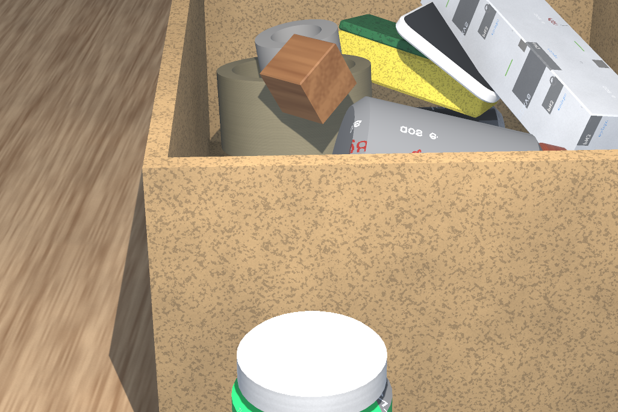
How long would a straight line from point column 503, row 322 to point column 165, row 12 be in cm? about 72.8 cm
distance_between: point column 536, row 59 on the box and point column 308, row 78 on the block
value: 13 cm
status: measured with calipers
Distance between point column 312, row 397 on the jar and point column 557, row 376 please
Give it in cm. about 19.5 cm
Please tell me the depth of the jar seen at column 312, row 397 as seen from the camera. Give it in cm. about 47.1 cm
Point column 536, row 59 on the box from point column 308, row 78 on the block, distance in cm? 13 cm
